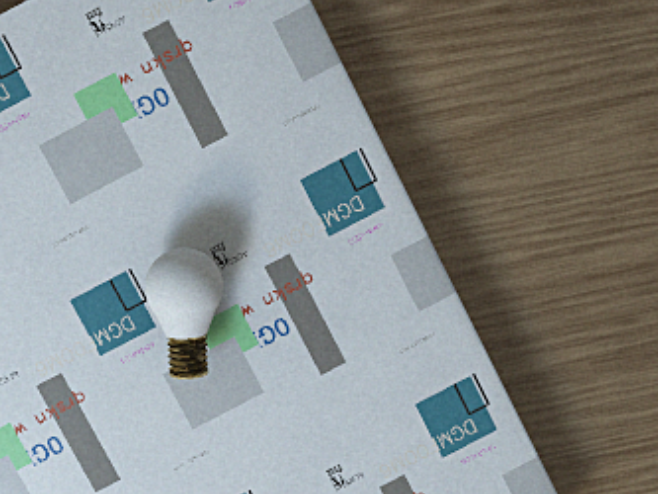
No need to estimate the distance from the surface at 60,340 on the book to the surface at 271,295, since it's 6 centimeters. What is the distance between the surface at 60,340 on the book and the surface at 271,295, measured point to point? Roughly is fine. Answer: 6 centimeters.
